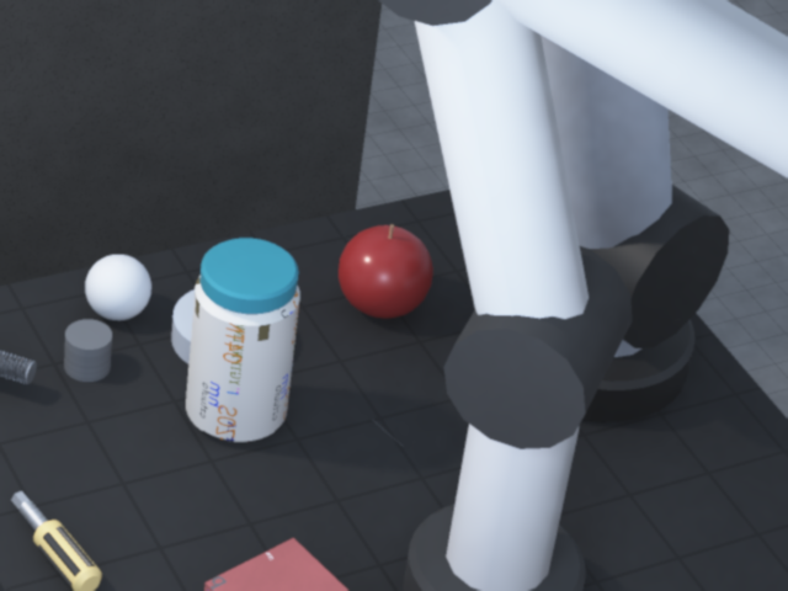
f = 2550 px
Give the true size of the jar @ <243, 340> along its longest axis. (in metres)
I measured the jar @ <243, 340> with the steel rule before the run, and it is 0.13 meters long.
It's 0.13 meters long.

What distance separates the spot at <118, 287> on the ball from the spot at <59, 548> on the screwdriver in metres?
Straight line: 0.23 meters.

